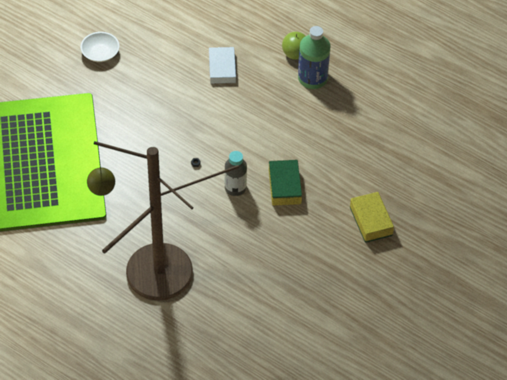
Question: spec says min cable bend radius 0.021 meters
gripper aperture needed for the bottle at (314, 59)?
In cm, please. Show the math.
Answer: Depth: about 345.8 cm
Edge pixels: (299, 56), (329, 58)
Size in pixels = sqrt((329 - 299)^2 + (58 - 56)^2) = 30 px
Focal length: about 1520 px
Physical size = depth * size in pixels / focal length = 345.8 * 30 / 1520 = 6.8 cm
